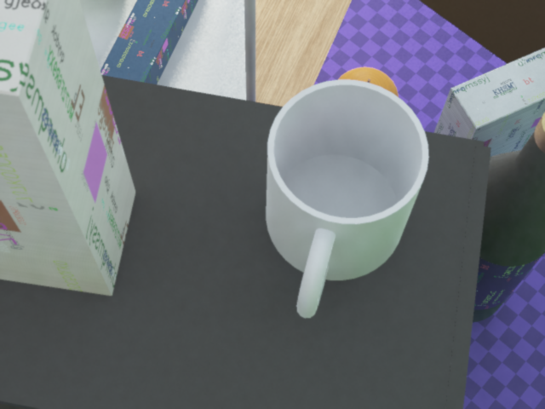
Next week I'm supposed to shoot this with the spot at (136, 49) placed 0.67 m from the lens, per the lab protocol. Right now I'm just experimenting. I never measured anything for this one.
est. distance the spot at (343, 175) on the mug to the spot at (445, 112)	0.231 m
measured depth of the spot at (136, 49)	0.878 m
